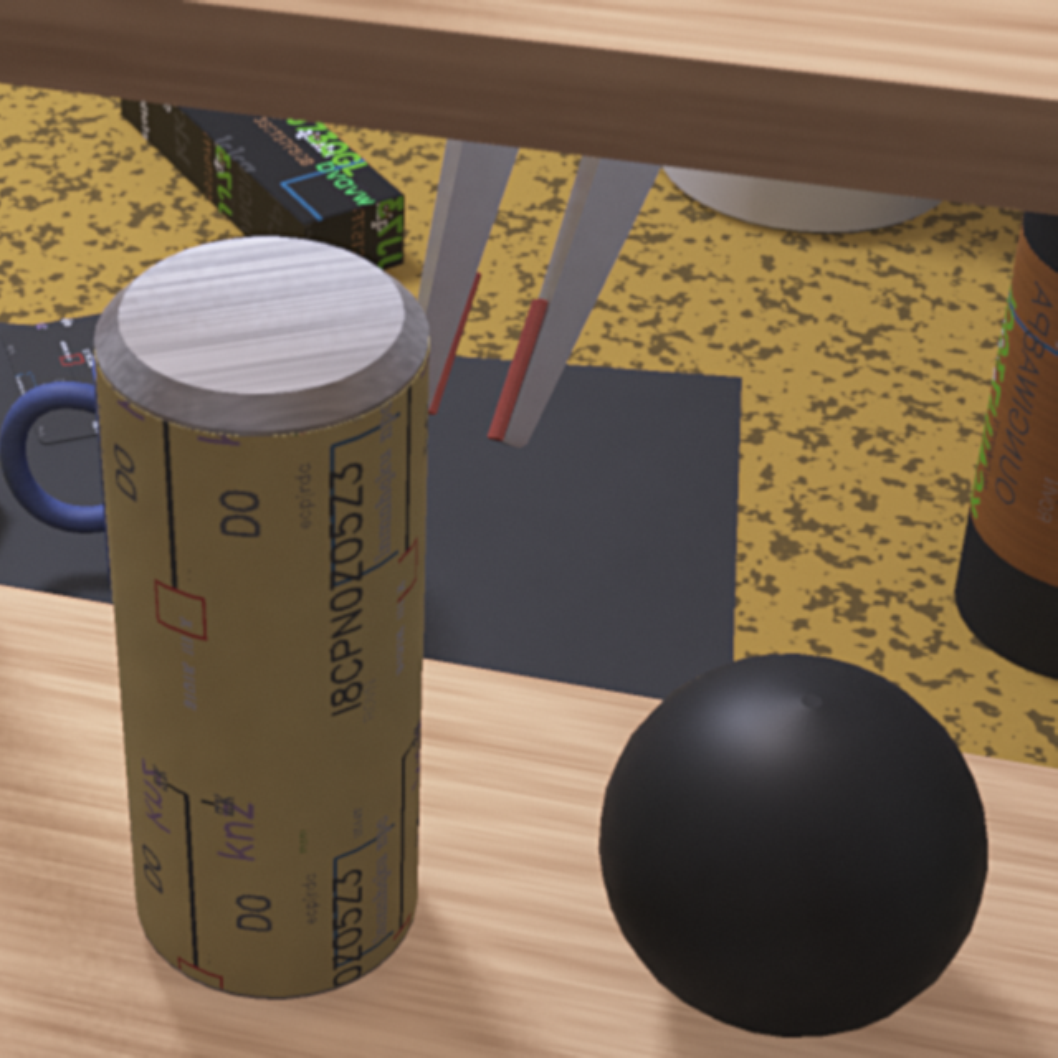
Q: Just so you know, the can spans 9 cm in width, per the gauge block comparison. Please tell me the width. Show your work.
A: Real span ≈ 9.0 cm (as stated)
Answer: 9.0 cm
